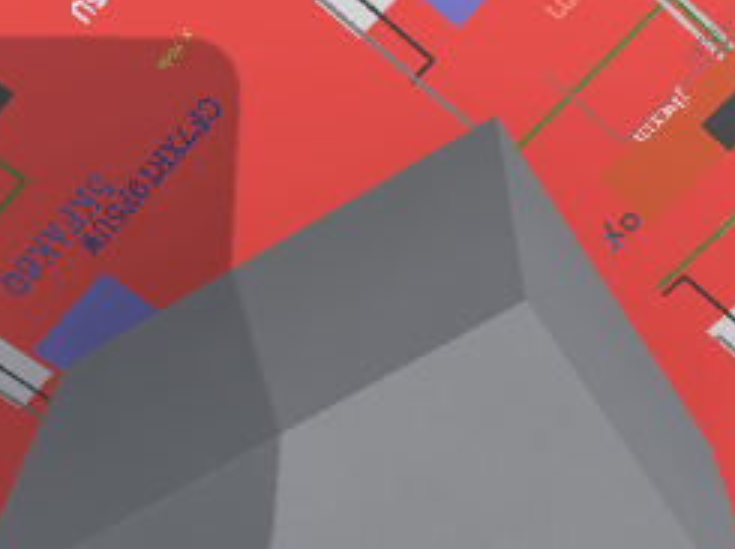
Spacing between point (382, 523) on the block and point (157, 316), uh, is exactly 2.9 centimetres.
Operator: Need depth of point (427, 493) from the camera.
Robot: roughly 7 centimetres
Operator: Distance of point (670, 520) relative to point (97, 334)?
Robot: roughly 4.4 centimetres
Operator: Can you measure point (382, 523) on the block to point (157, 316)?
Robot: 2.9 centimetres
